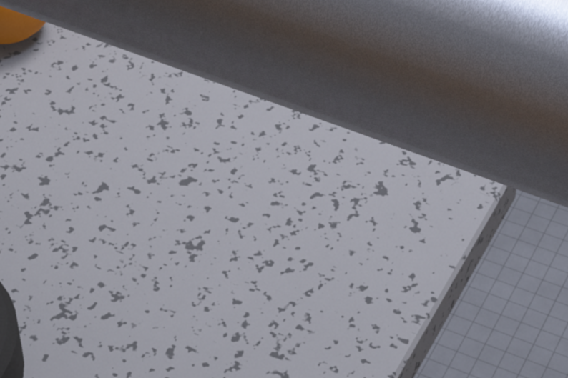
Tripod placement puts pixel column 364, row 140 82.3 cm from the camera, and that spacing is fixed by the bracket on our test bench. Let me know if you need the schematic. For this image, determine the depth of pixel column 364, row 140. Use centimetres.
Seen from the camera, pixel column 364, row 140 lies at a depth of 82.3 cm.

